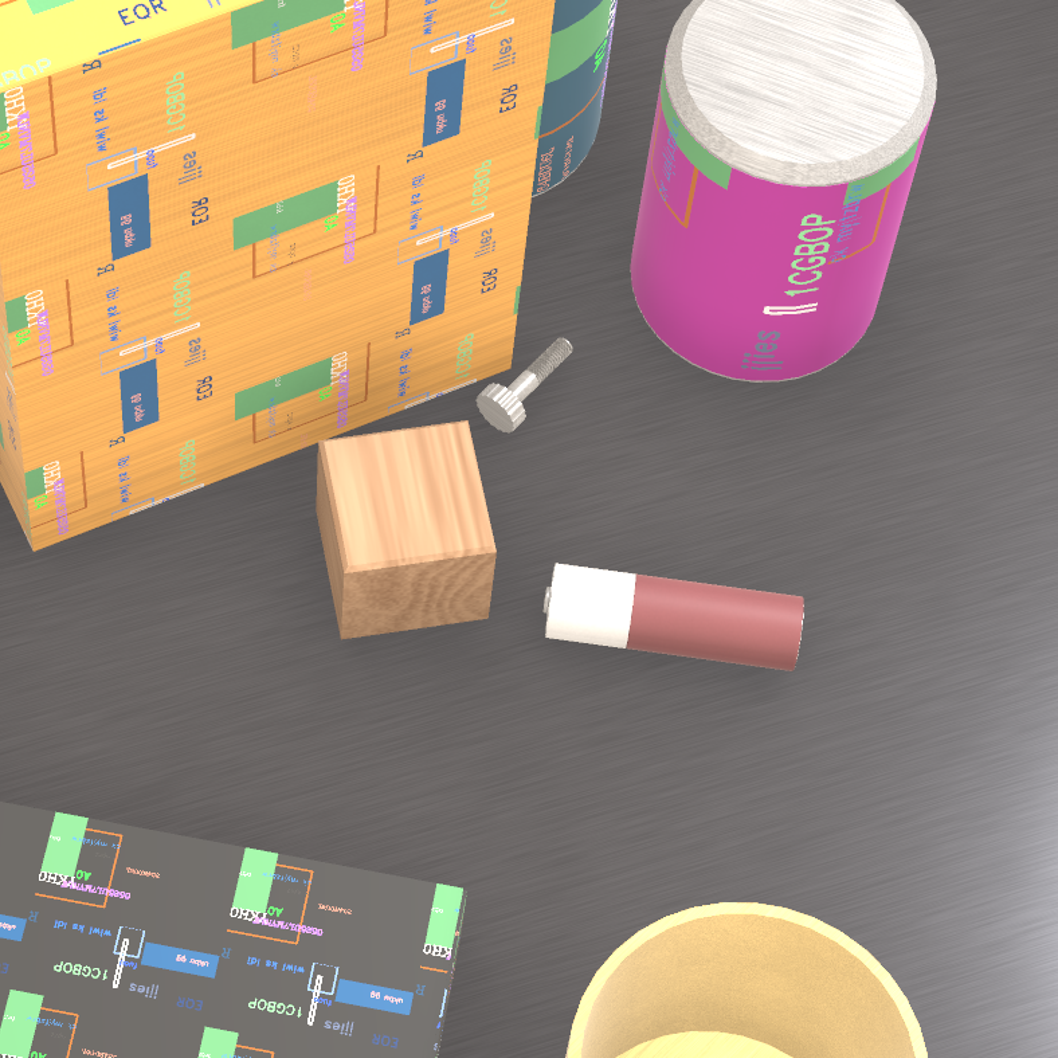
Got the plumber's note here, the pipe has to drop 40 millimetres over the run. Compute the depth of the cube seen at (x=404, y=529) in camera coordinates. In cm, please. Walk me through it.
Physical span ≈ 4.6 cm
Edge pixels: (323, 541), (488, 517)
Span in the image = √((488 - 323)² + (541 - 517)²) = 167 px
Focal length ≈ 3570 px
Distance = focal length · physical span / span in the image = 3570 · 4.6 / 167 = 98.3 cm
